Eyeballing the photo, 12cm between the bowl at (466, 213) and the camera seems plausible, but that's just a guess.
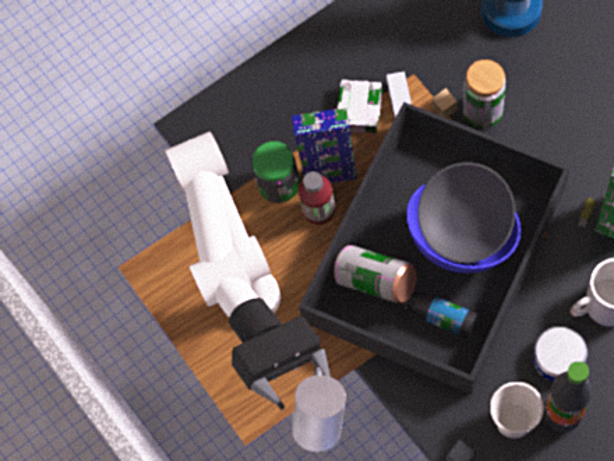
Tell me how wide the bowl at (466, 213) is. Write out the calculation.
Depth ≈ 207.5 cm
Edges: (417, 213), (514, 213)
Size in the image = 514 − 417 = 97 px
Focal length ≈ 1290 px
Real size = depth × size in the image / focal length = 207.5 × 97 / 1290 = 15.6 cm
